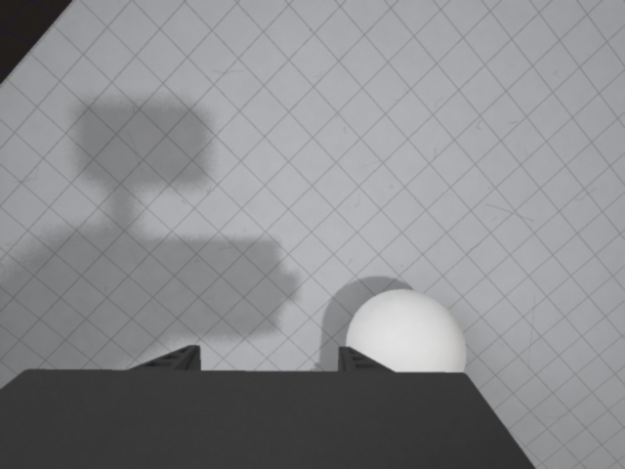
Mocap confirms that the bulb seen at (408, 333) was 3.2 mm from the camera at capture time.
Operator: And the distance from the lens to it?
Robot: It looks closer to 167 mm, so I'd double-check that 3.2 mm.
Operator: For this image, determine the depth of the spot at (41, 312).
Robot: roughly 210 mm
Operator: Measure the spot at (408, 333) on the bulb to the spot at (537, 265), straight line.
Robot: roughly 102 mm
